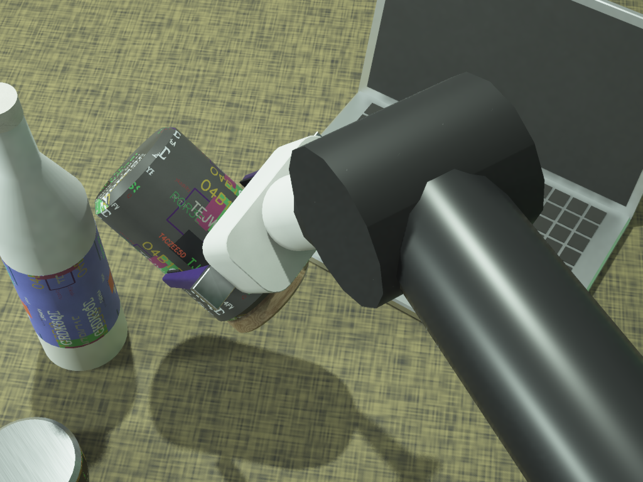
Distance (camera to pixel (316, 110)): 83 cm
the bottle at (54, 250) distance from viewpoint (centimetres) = 57.9
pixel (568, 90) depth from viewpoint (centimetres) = 72.8
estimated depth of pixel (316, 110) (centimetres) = 83
